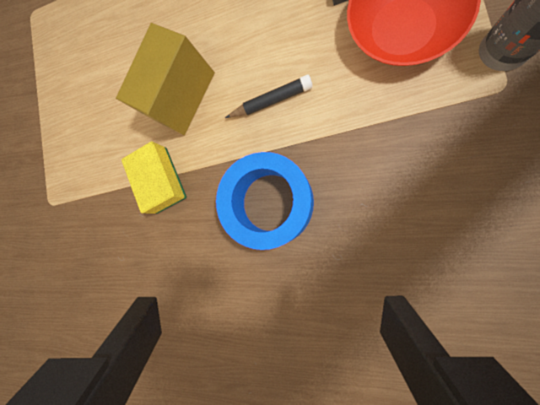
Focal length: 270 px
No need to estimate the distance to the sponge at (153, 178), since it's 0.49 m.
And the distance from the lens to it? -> 0.49 m.
